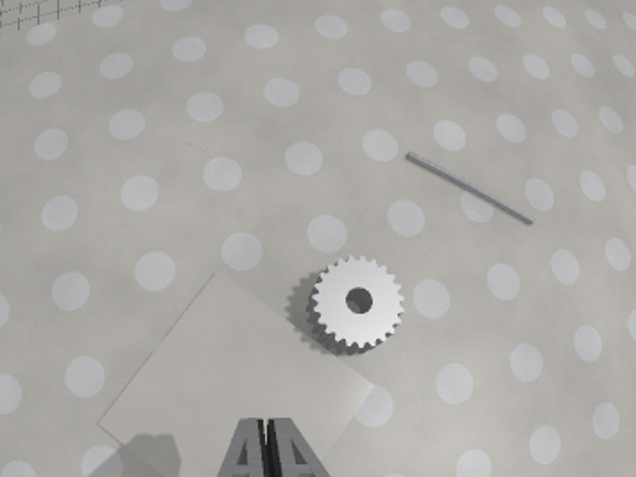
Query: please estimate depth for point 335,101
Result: 25.2 centimetres
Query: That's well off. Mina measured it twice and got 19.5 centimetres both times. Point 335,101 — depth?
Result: 19.5 centimetres
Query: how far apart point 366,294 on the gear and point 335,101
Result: 7.5 centimetres
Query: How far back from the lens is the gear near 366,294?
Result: 15.8 centimetres
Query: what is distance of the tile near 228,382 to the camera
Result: 15.3 centimetres
